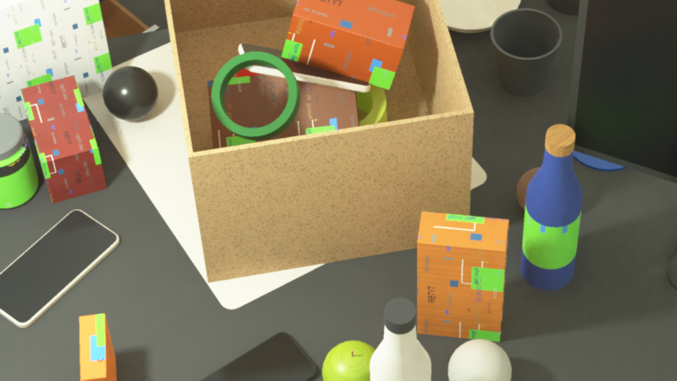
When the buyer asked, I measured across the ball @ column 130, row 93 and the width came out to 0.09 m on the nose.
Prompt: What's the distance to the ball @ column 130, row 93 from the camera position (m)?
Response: Around 2.71 m

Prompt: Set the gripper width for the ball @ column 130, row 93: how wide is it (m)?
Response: 0.09 m

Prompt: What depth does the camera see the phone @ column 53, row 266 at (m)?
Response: Around 2.56 m

